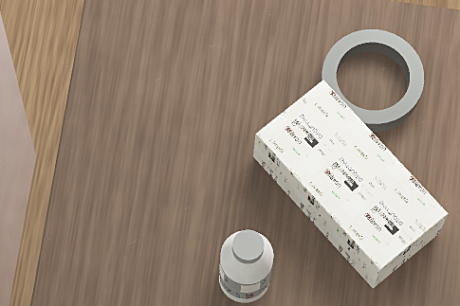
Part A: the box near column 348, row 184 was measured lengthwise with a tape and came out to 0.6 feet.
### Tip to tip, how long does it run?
0.6 feet

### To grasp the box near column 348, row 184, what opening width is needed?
approximately 0.3 feet

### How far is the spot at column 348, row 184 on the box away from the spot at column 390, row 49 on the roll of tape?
approximately 0.6 feet

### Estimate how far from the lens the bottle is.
approximately 5.1 feet

